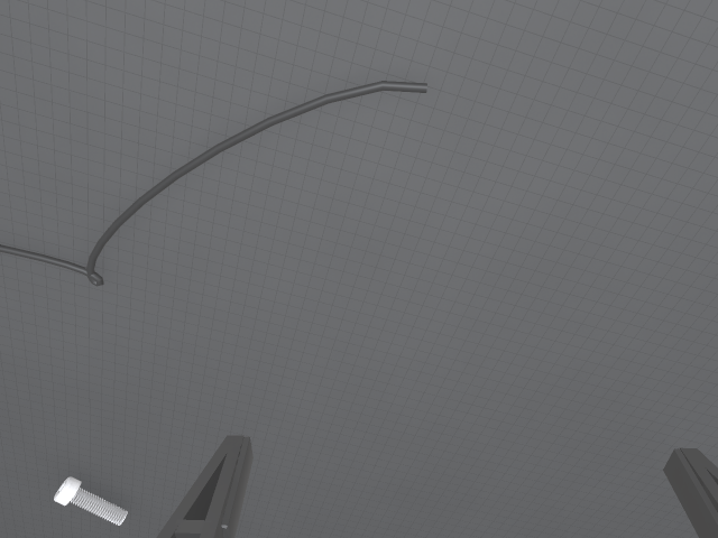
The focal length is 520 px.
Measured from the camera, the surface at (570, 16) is 21cm away.
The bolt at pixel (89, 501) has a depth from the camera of 39cm.
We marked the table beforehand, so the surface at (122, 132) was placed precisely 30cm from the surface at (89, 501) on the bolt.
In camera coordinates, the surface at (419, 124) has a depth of 23cm.
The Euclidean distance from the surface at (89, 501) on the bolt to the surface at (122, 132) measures 30cm.
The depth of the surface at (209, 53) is 22cm.
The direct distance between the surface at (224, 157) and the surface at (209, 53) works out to 5cm.
